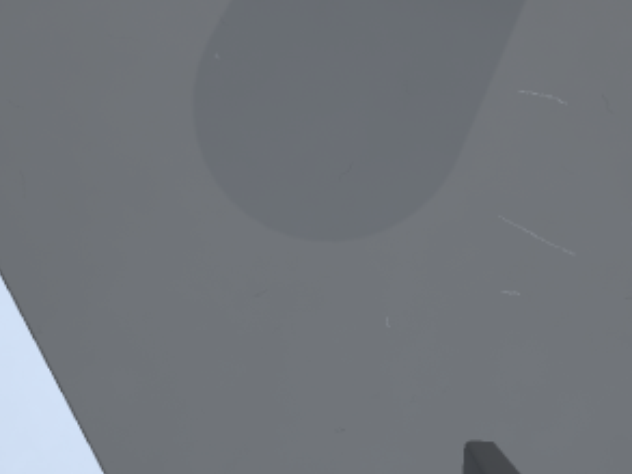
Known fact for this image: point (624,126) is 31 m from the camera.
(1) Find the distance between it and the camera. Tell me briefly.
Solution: I think there's been a mix-up: it looks like 30.7 centimetres, not 31 m.
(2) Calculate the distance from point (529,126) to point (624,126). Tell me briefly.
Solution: approx 3.8 centimetres
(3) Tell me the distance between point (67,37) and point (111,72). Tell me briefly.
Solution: The distance is about 2.1 centimetres.
